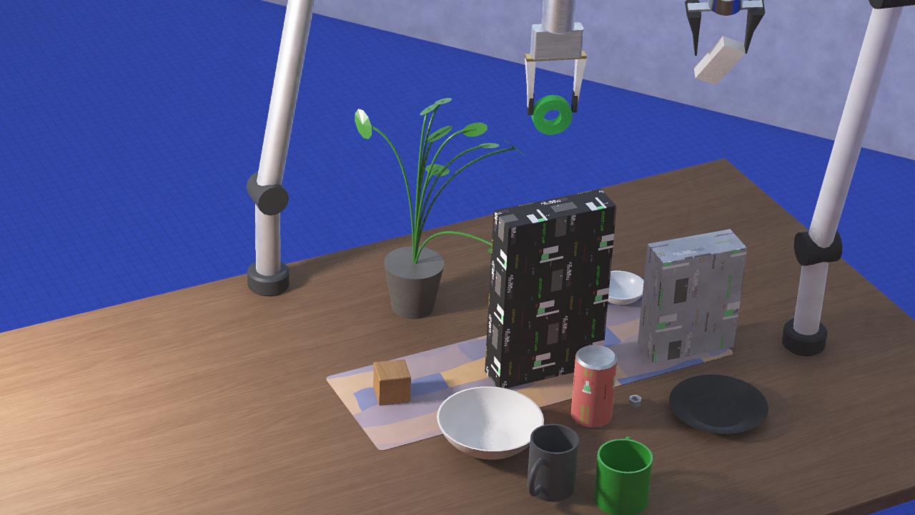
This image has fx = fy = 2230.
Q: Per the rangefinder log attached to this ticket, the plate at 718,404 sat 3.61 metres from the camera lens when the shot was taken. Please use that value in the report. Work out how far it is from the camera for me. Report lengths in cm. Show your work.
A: Depth = 361.0 cm (as stated)
No estimate is needed, so the answer is 361.0 cm.
